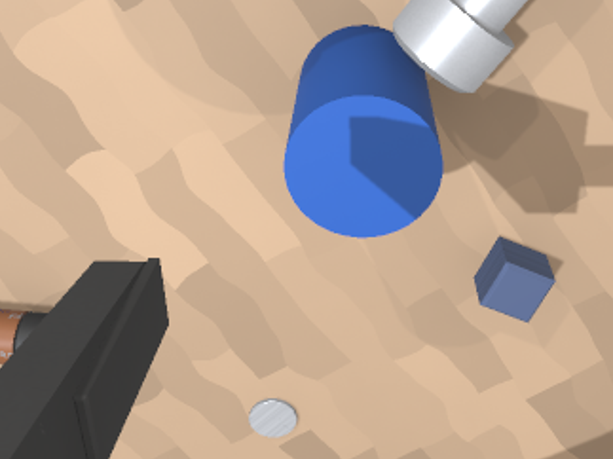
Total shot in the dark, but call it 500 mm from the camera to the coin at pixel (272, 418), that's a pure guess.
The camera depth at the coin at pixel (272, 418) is 321 mm.
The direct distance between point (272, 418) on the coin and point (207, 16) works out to 157 mm.
